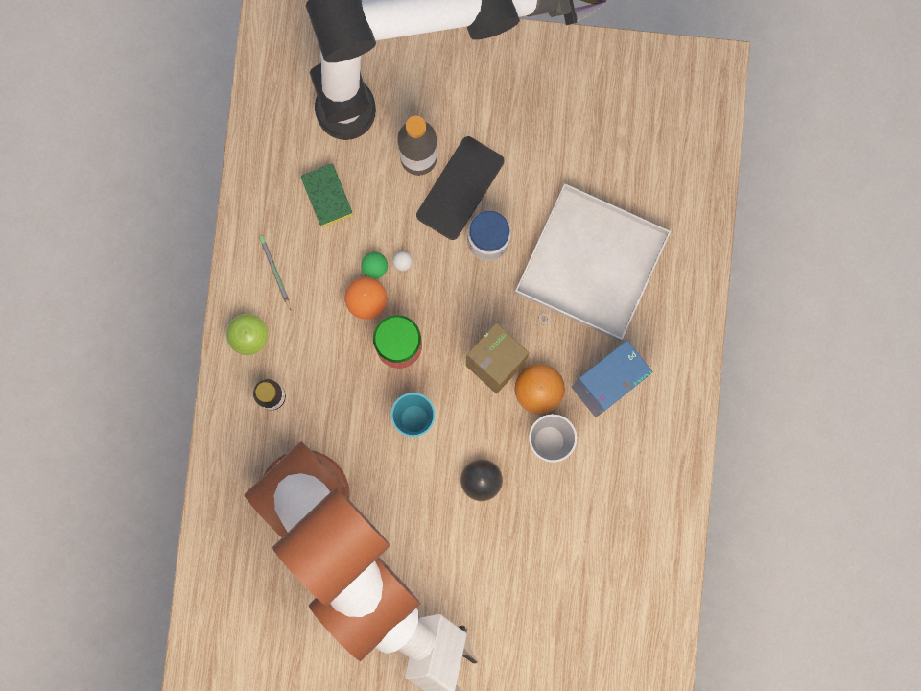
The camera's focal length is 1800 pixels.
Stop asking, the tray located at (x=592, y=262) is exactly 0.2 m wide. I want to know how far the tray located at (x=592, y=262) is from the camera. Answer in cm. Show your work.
True span ≈ 20.0 cm (your figure)
Edge pixels: (539, 238), (645, 286)
Span in pixels = √((645 - 539)² + (286 - 238)²) = 116 px
Depth = focal length · true span / span in pixels = 1800 · 20.0 / 116 = 310.3 cm
